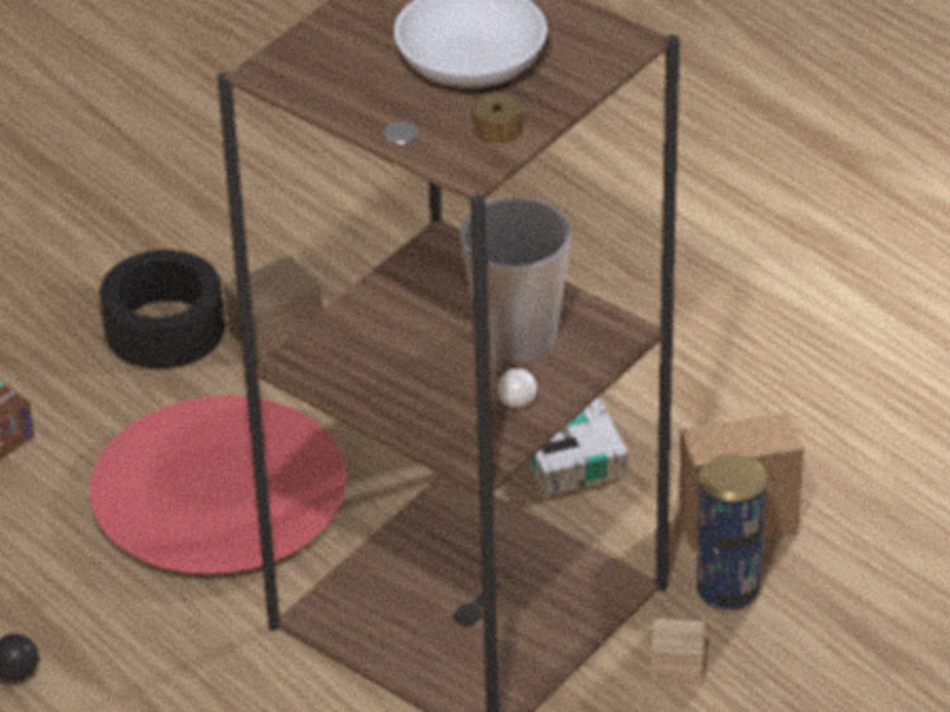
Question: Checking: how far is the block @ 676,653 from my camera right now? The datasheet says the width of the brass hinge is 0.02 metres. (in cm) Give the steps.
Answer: True size ≈ 4.0 cm
Opposite edges: (651, 651), (701, 654)
Size in pixels = √((701 − 651)² + (654 − 651)²) = 50 px
Focal length ≈ 3390 px
Depth = focal length × true size / size in pixels = 3390 × 4.0 / 50 = 271.2 cm
